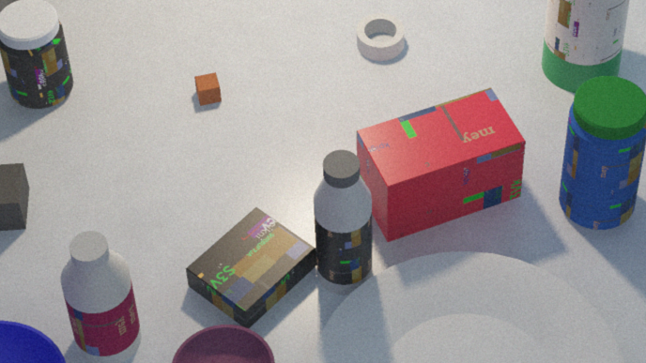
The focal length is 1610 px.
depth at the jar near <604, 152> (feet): 4.4
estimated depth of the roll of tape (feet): 5.1
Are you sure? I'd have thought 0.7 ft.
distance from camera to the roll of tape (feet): 5.1
